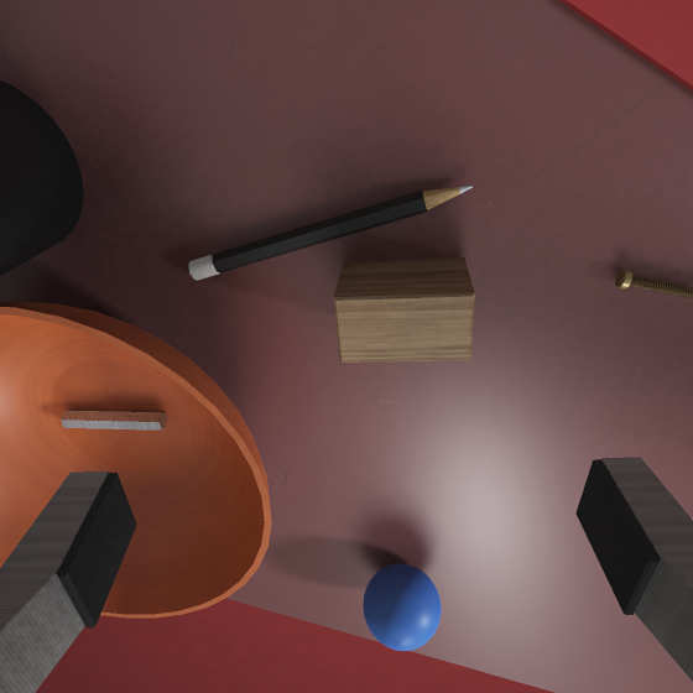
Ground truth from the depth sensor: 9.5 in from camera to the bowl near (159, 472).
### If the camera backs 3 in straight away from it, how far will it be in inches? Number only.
12.5

